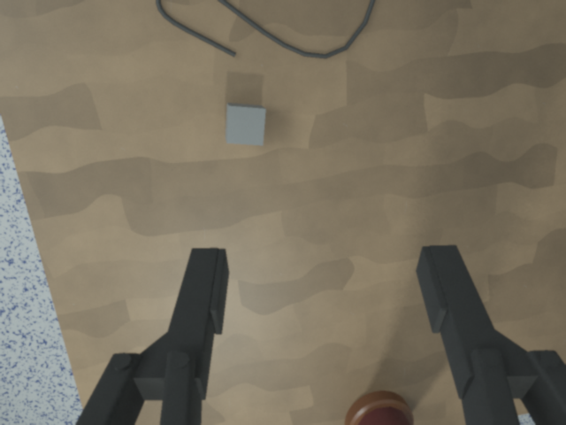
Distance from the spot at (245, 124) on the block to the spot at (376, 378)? around 374 mm
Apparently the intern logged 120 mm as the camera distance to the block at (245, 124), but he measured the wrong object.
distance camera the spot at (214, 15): around 431 mm
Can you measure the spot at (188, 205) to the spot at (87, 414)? around 383 mm
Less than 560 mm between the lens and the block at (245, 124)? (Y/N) Y
